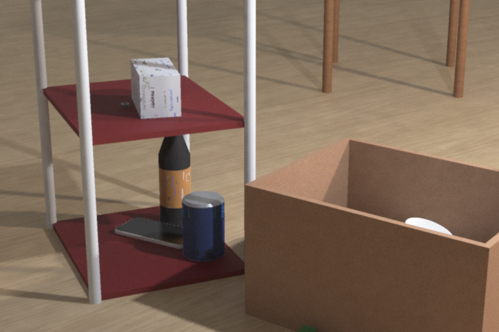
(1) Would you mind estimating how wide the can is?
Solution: 0.07 m
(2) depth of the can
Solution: 1.69 m
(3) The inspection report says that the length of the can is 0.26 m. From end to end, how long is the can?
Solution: 0.26 m
